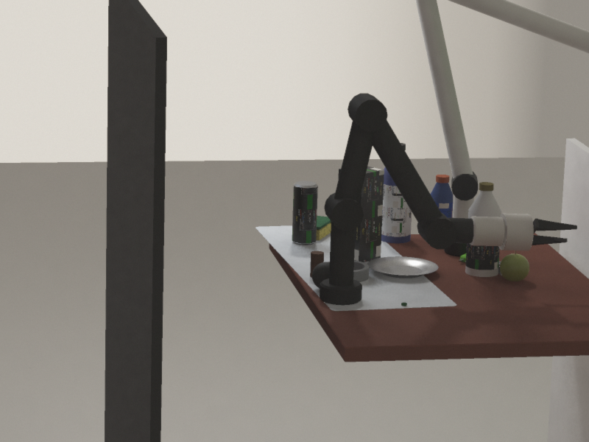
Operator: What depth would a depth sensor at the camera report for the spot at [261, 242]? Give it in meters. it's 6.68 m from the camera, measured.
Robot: 6.68 m
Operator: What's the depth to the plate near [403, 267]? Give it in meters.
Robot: 3.88 m
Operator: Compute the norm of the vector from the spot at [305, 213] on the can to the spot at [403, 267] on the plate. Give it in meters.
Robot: 0.24 m
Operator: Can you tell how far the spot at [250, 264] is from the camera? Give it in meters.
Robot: 6.43 m
